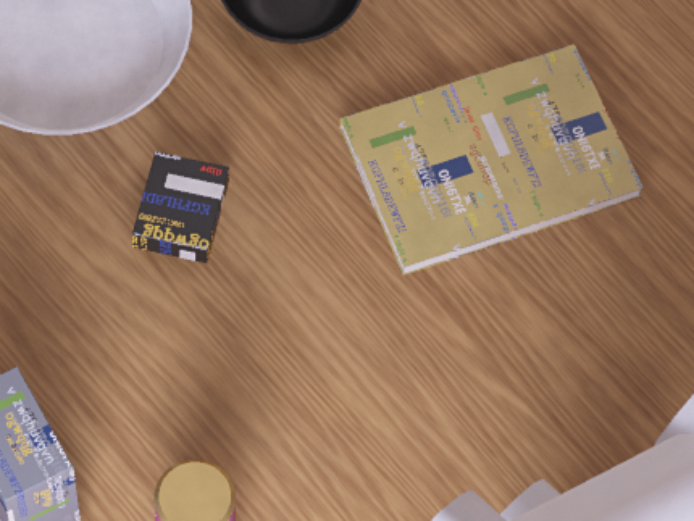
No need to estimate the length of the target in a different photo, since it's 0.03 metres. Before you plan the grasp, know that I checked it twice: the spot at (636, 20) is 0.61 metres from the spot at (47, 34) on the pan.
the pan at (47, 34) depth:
2.67 metres
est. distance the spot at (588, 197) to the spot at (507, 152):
0.09 metres
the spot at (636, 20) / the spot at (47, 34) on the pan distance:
0.61 metres
